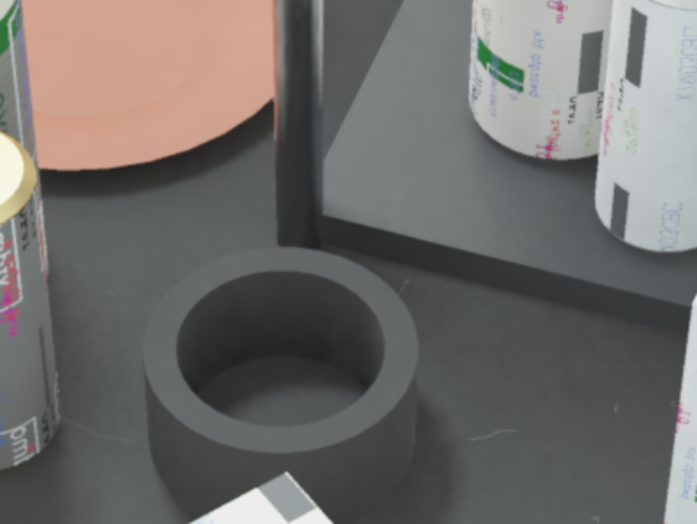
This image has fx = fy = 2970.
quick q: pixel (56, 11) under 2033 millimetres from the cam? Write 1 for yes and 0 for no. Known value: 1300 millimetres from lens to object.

1

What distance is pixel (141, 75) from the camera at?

It's 1272 millimetres away.

